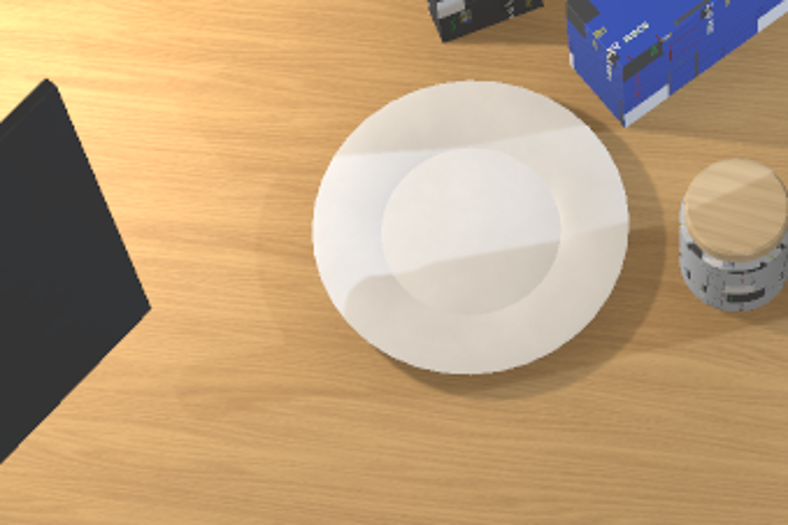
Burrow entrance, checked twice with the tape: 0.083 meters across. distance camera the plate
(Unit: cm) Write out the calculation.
Physical size ≈ 20.4 cm
Edges: (312, 227), (626, 227)
Size in pixels = 626 − 312 = 314 px
Focal length ≈ 3230 px
Distance from the camera = focal length × physical size ÷ size in pixels = 3230 × 20.4 ÷ 314 = 209.8 cm
